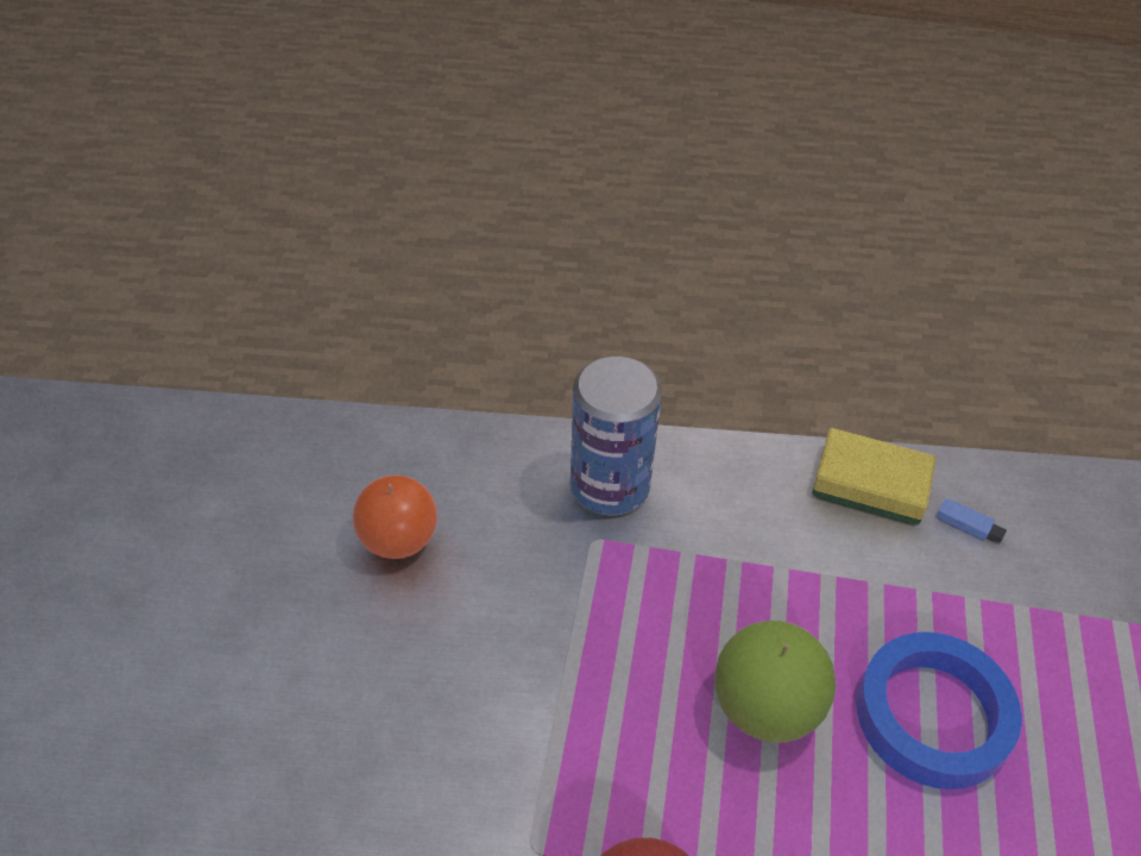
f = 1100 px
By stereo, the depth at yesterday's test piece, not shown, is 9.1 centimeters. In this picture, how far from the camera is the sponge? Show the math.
Physical size ≈ 6.0 cm
Edges: (866, 511), (884, 443)
Apparent size = √((884 - 866)² + (511 - 443)²) = 70 px
Depth = focal length · physical size / apparent size = 1100 · 6.0 / 70 = 94.3 cm
